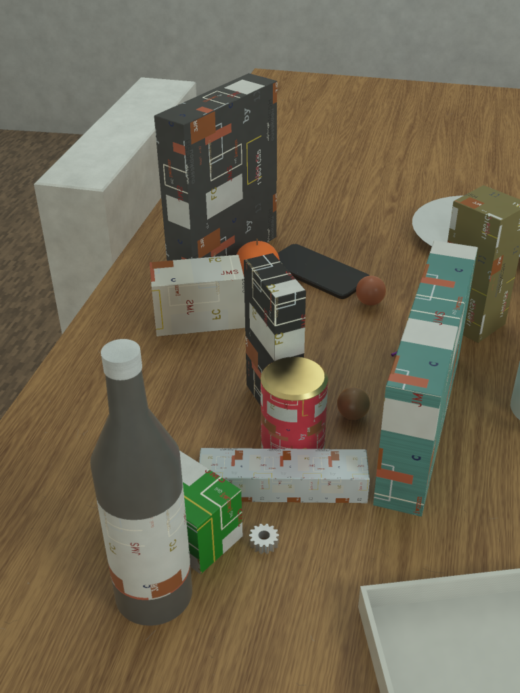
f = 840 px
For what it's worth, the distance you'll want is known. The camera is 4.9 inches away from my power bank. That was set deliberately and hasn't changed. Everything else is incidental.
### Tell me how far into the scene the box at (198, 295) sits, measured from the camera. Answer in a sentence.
The scene depth at the box at (198, 295) is 44.7 inches.

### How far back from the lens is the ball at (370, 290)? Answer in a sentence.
In camera coordinates, the ball at (370, 290) has a depth of 47 inches.

